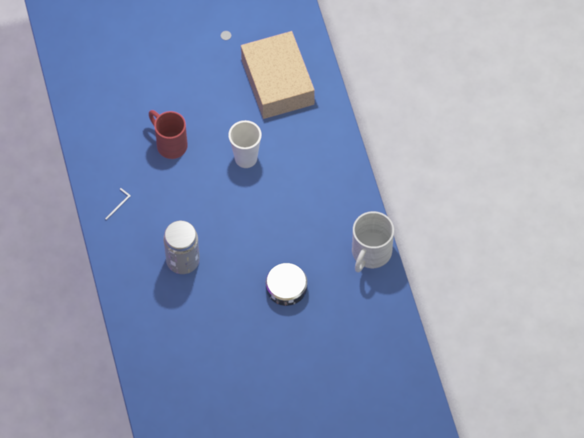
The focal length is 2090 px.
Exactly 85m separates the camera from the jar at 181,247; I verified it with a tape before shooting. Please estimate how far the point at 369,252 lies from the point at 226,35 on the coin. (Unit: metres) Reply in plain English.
Straight line: 0.64m.
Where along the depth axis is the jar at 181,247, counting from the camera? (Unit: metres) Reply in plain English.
I think there's been a mix-up: it looks like 4.2m, not 85m.
